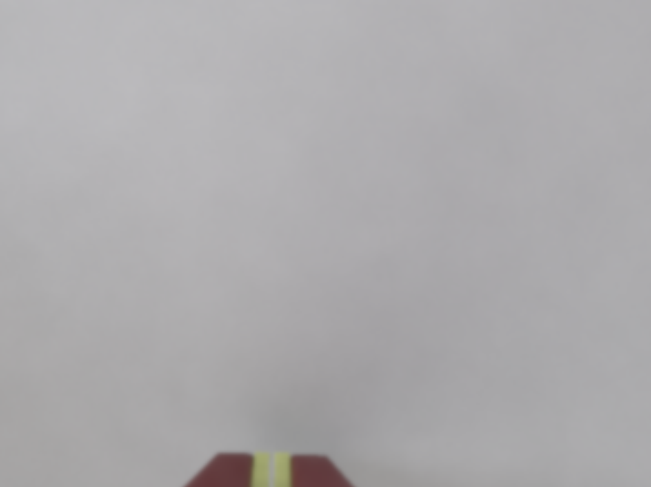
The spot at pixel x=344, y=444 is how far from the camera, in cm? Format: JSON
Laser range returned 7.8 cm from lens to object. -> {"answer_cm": 7.8}
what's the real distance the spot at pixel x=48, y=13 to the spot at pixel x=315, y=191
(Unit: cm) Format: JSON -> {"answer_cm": 3.6}
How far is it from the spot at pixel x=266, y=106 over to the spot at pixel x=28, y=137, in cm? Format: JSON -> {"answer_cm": 2.9}
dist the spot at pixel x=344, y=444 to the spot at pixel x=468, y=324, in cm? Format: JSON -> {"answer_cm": 1.9}
